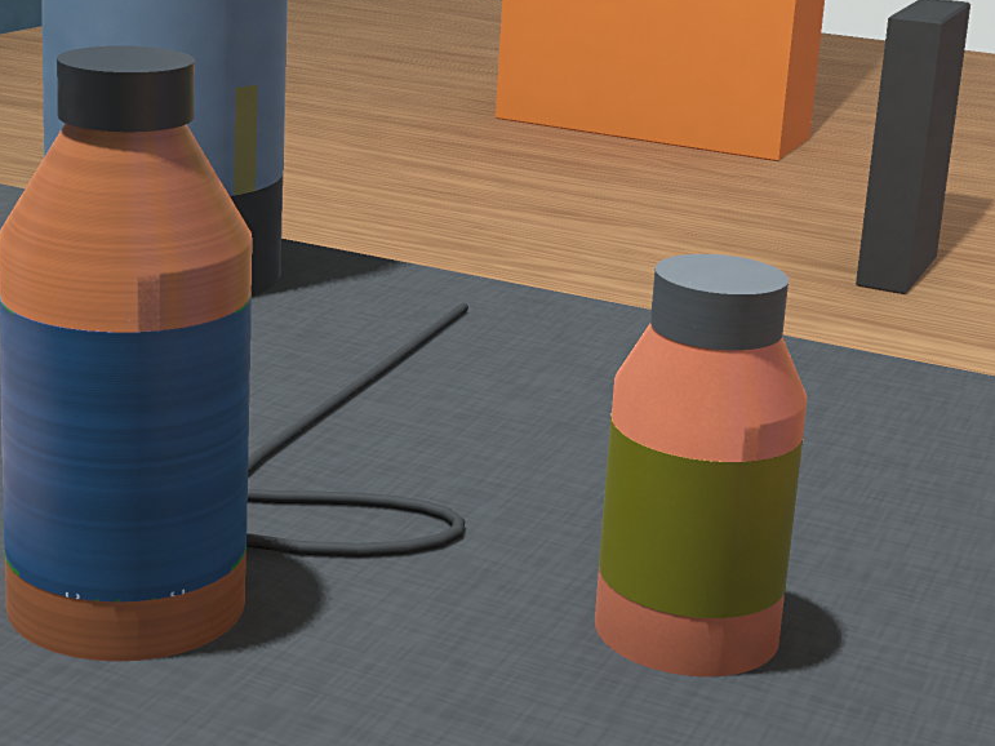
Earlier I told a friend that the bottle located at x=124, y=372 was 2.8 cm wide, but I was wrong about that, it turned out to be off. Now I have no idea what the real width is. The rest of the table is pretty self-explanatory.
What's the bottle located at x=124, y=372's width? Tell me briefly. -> Looks like 5.5 cm.
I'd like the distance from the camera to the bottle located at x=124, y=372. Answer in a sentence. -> It's 39.1 cm away.
